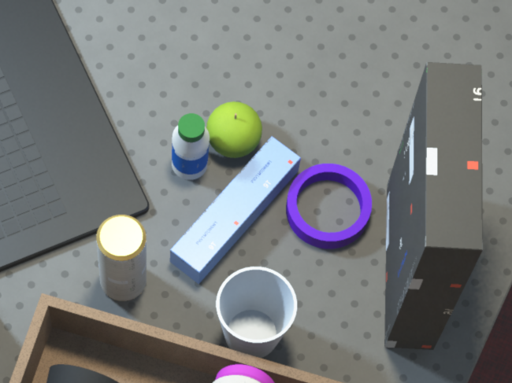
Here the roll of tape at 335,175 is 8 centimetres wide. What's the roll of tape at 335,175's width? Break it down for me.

Physical size = 8.0 cm (as stated)
No estimate is needed, so the answer is 8.0 cm.
